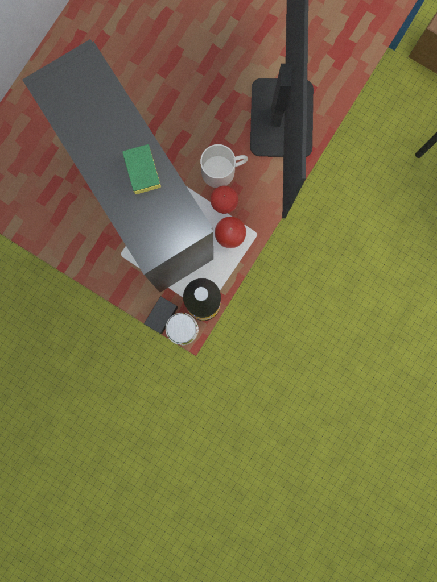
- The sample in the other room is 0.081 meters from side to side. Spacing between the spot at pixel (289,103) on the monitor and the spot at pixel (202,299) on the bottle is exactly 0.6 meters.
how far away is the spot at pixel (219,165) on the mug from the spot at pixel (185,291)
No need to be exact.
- about 0.5 meters
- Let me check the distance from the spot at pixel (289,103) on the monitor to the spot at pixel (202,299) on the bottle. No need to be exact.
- 0.6 meters
